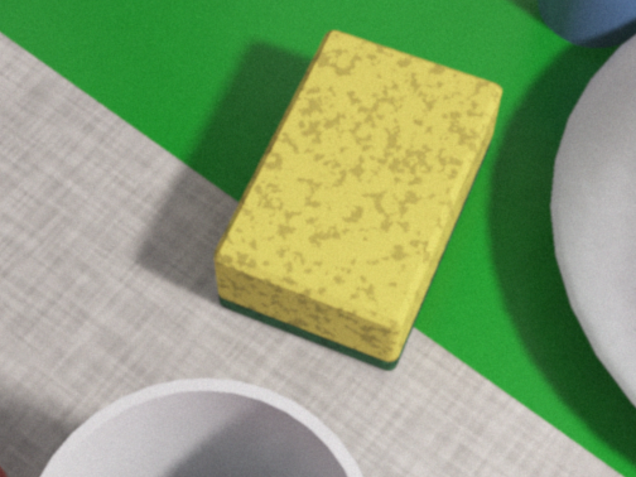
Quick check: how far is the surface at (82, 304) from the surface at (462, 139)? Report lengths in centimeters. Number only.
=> 12.5
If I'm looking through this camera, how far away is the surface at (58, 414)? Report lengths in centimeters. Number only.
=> 41
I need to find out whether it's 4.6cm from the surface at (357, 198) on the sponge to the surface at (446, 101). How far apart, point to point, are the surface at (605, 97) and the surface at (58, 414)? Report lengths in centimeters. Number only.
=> 19.3
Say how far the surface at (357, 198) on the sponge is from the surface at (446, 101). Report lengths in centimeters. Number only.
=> 4.3
